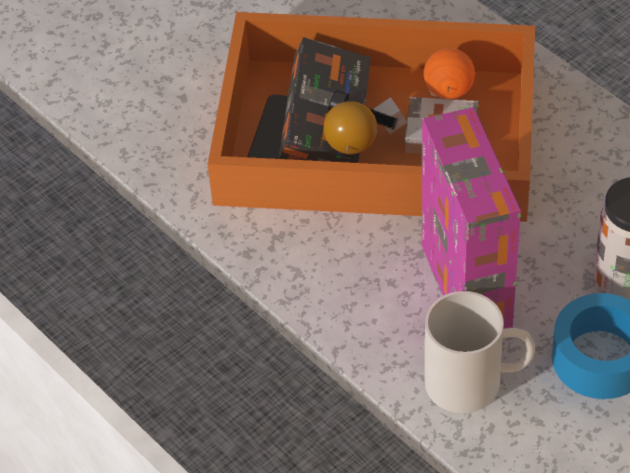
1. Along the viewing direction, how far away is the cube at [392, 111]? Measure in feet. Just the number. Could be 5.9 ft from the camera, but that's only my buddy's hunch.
7.3
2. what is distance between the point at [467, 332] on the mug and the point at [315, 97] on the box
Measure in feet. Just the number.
1.3
